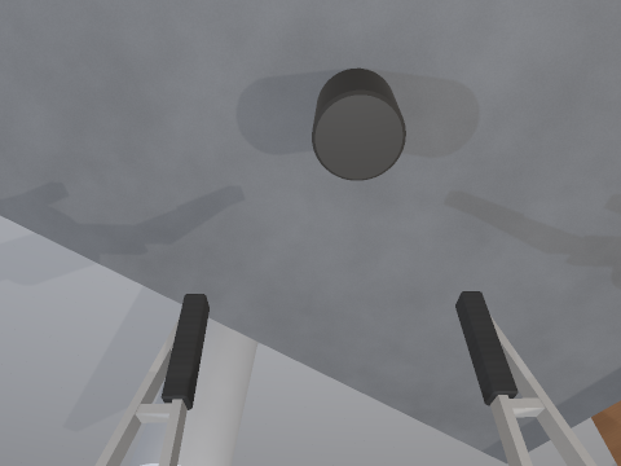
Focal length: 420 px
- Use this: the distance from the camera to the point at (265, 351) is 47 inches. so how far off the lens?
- 47 inches
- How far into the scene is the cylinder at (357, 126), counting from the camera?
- 6.6 inches
